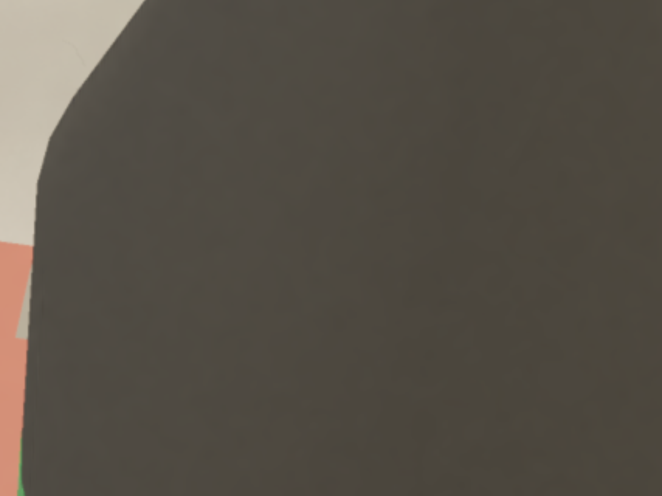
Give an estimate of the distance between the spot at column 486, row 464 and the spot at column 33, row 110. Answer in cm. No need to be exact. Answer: about 32 centimeters
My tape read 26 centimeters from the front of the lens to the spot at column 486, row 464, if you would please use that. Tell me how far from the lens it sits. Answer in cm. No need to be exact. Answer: 26 centimeters
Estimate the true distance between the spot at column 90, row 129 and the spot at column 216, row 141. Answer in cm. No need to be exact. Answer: about 2 centimeters
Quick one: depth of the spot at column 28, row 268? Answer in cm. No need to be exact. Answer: about 52 centimeters
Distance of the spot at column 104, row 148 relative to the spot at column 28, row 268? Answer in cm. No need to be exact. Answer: about 25 centimeters
